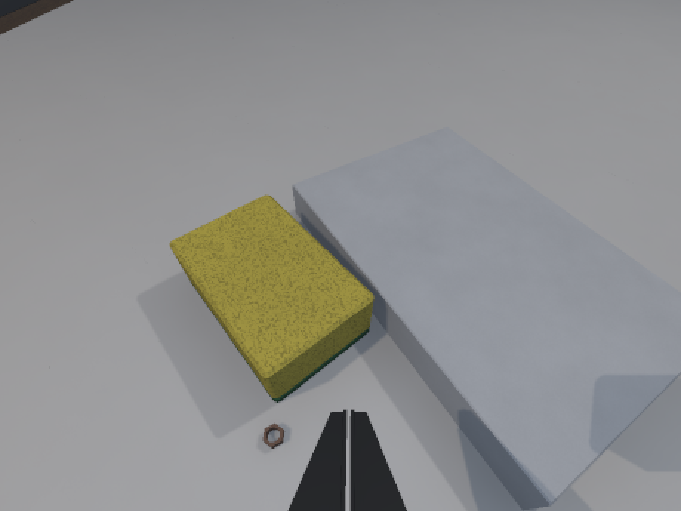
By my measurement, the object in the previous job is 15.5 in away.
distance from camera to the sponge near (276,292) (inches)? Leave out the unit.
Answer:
7.4
